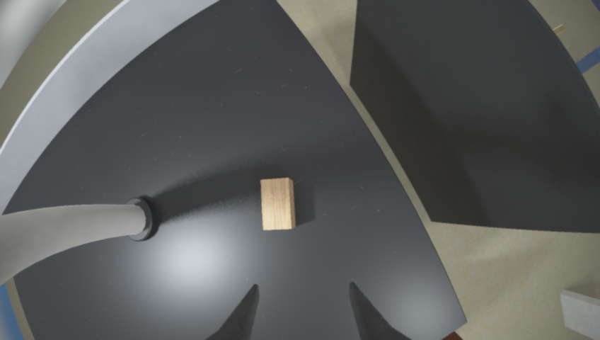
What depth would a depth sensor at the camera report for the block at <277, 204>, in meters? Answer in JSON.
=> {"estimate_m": 0.387}
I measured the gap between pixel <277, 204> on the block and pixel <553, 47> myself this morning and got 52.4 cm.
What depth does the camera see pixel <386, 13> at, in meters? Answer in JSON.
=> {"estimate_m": 0.663}
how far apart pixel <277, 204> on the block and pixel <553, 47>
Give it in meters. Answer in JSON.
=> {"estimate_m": 0.524}
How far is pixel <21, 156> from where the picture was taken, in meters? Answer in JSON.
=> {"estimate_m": 0.489}
